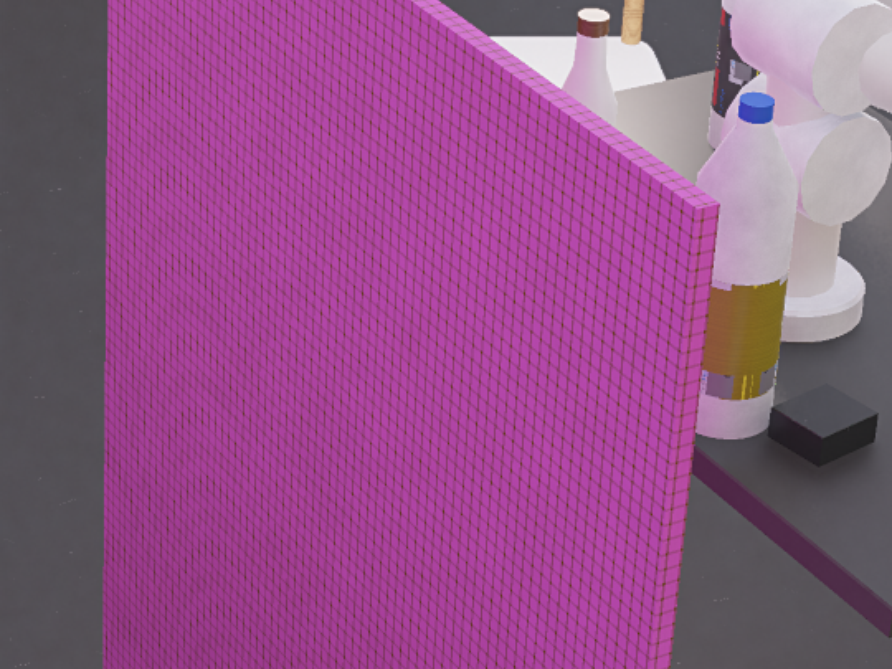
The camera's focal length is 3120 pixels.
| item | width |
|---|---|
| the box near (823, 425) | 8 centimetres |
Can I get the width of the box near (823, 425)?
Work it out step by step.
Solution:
Physical size = 8.0 cm (from the question)
So the width is 8.0 cm.
